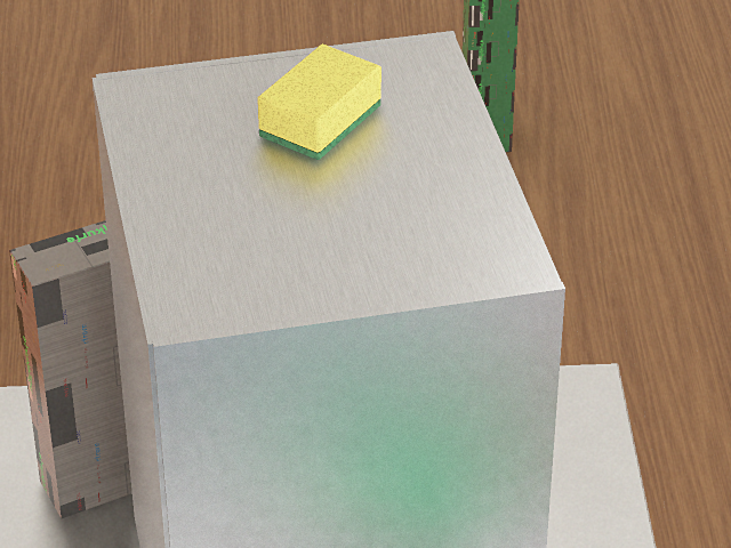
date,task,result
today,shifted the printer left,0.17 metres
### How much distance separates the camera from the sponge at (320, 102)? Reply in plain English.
Along the camera's viewing axis, the sponge at (320, 102) is 1.68 metres out.

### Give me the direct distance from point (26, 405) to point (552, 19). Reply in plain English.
The straight-line distance between point (26, 405) and point (552, 19) is 2.23 metres.

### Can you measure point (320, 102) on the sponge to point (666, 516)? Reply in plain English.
Point (320, 102) on the sponge and point (666, 516) are 1.71 metres apart.

